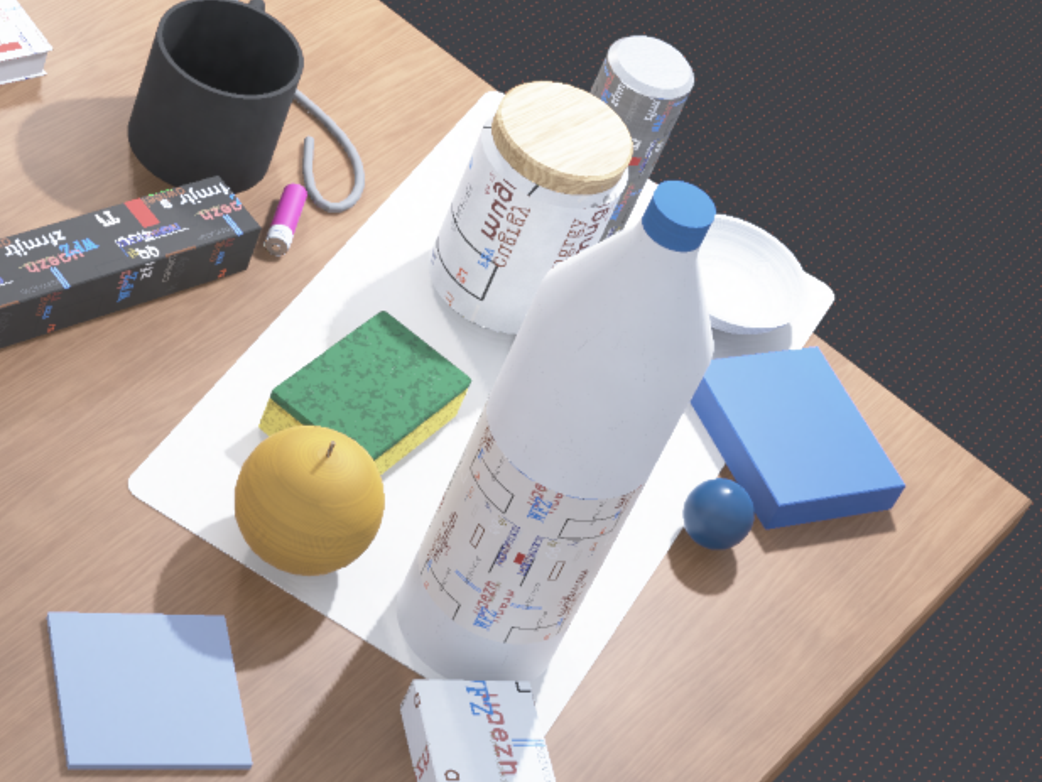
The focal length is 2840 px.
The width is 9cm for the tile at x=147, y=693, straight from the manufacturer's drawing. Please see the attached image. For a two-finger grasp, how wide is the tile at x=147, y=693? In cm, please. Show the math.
Real size ≈ 9.0 cm (from the question)
Answer: 9.0 cm
